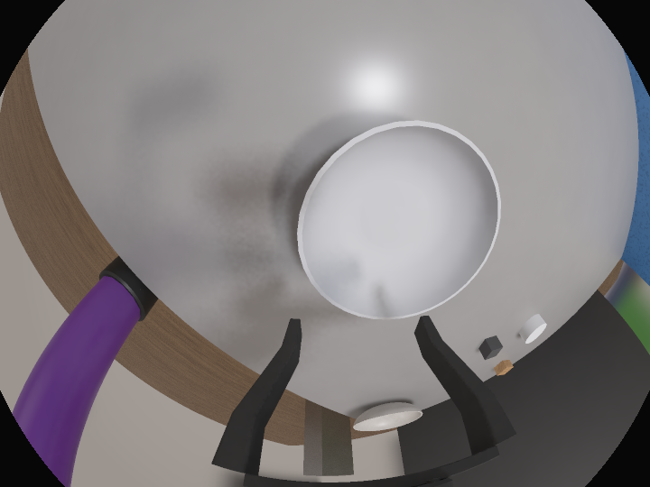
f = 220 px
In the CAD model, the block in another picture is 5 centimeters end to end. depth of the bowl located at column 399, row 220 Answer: The z-distance from the camera to the bowl located at column 399, row 220 is 17.1 centimeters.
